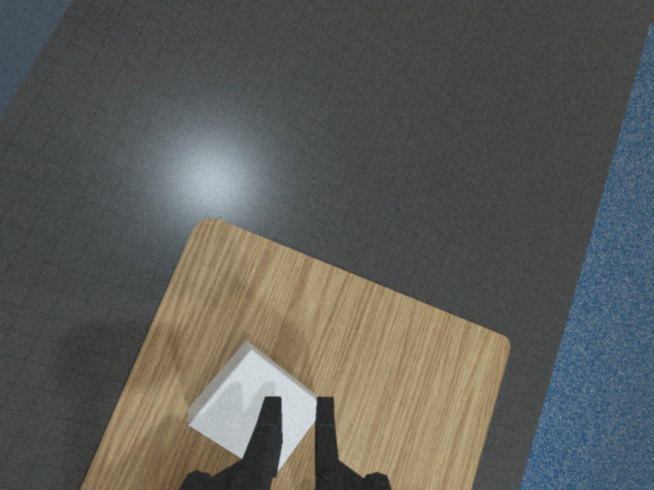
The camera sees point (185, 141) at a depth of 23.3 cm.
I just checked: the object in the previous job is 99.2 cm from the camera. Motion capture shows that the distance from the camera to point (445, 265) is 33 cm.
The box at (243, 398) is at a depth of 22.8 cm.
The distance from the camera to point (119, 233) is 21.8 cm.
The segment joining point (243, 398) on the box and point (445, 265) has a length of 22.3 cm.
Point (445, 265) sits 33 cm from the camera.
